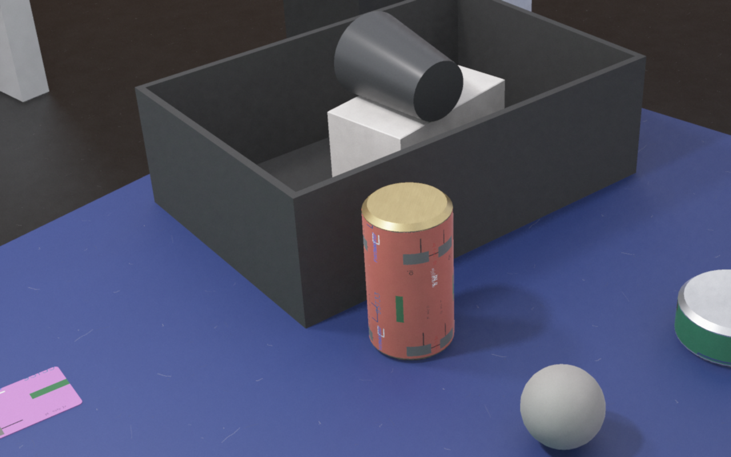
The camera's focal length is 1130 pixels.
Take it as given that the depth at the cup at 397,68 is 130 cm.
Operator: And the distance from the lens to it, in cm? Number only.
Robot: 130
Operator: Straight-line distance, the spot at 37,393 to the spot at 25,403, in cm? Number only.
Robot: 1.6
